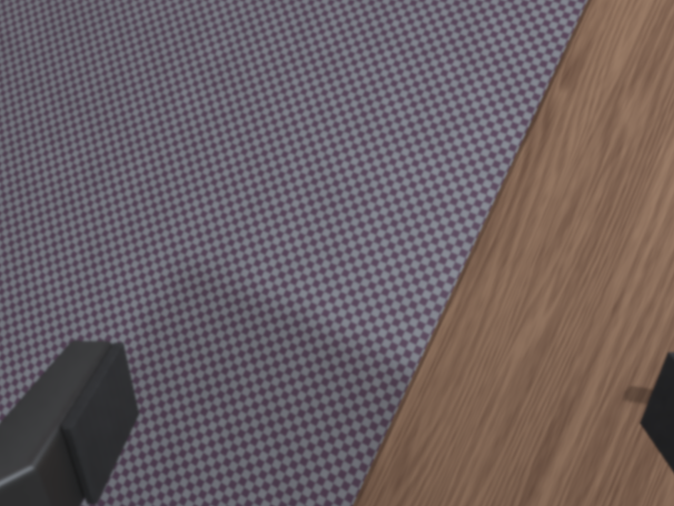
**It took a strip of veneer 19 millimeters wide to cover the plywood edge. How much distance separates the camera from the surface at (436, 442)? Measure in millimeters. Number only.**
233

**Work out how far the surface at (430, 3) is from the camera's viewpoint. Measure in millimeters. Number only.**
1169

